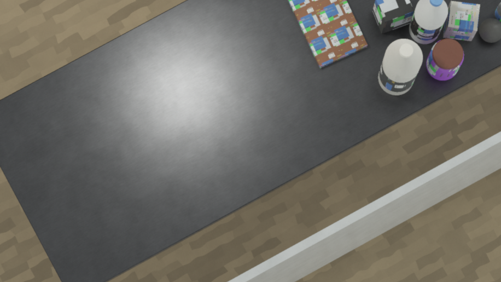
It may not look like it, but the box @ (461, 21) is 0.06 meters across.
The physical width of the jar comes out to 0.06 meters.
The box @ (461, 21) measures 0.06 meters across.
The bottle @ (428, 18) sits 2.92 meters from the camera.
